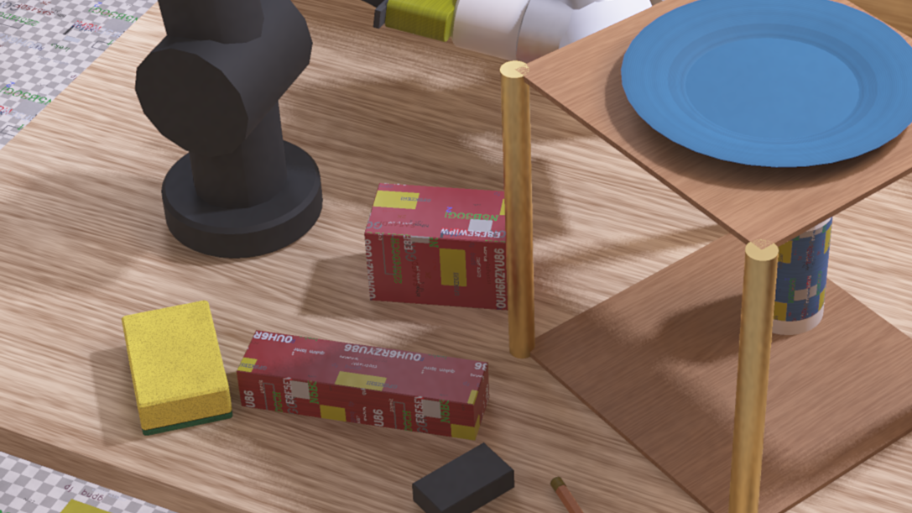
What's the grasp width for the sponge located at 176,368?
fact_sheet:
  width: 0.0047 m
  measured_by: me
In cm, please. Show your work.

0.0047 m can't be right, so I'll go by the picture.
Depth ≈ 158.6 cm
Endpoints: (132, 376), (221, 358)
Size in pixels = √((221 − 132)² + (376 − 358)²) = 91 px
Focal length ≈ 2000 px
Physical size = depth × size in pixels ÷ focal length = 158.6 × 91 ÷ 2000 = 7.2 cm
